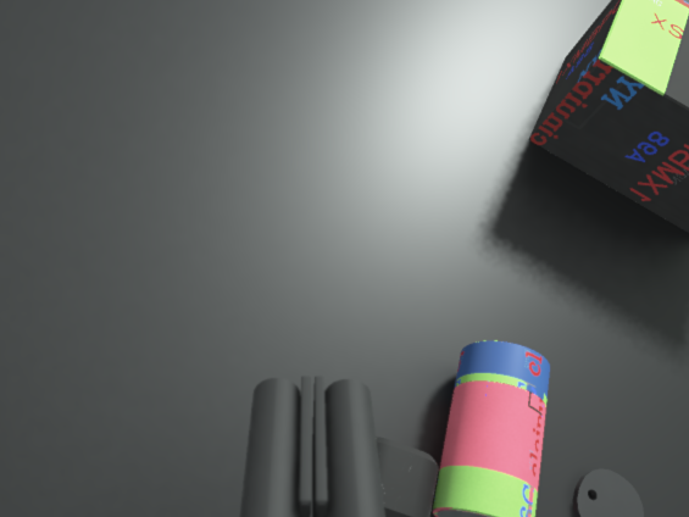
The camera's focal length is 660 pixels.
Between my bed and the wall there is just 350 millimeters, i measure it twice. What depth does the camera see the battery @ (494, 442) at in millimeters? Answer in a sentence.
The camera depth at the battery @ (494, 442) is 221 millimeters.
